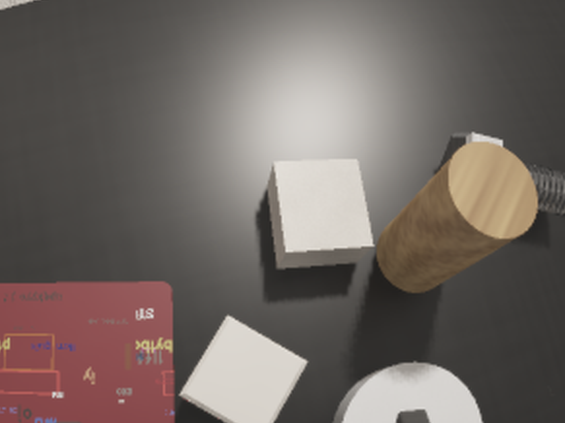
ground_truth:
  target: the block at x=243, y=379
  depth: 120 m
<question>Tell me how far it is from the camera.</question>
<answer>About 125 millimetres, going by the photo. Is 120 m a typo?</answer>
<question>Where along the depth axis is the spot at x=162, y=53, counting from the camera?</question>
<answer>186 millimetres.</answer>
